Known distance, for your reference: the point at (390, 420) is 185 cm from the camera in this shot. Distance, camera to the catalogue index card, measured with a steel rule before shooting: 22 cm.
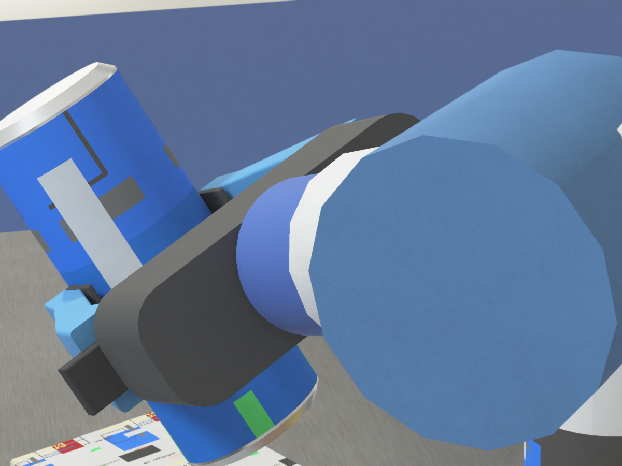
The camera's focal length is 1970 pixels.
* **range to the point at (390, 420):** 185 cm.
